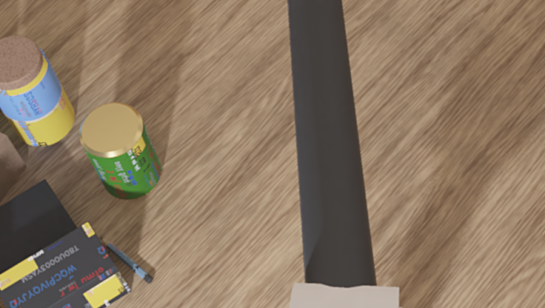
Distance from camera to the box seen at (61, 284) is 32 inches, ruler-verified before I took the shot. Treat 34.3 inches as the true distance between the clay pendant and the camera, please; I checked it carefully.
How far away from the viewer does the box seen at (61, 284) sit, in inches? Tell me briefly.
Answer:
From what you told me, 32 inches.
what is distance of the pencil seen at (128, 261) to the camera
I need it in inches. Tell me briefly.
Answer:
It's 34.3 inches away.
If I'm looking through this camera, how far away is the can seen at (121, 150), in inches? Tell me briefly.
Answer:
The camera is 33.1 inches from the can seen at (121, 150).
